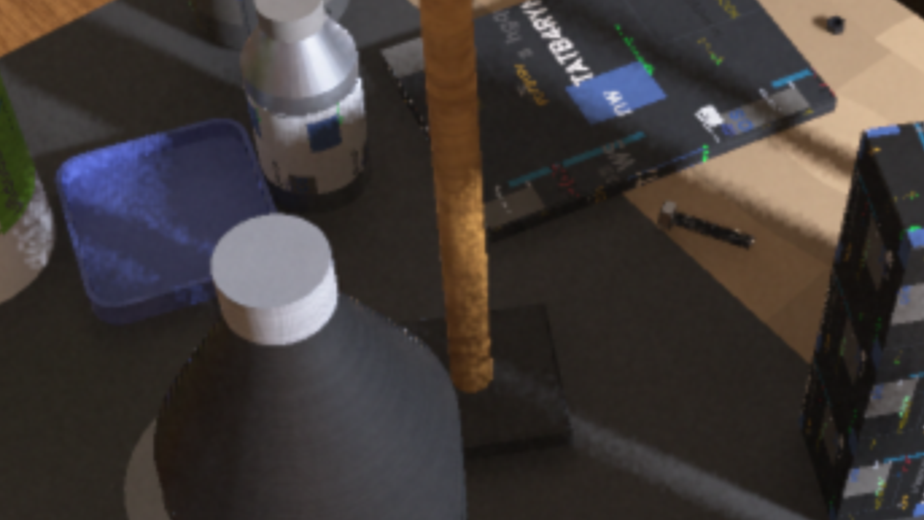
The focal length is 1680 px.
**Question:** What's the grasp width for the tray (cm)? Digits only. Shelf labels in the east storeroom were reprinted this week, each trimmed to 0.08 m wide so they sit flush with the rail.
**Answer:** 9.7

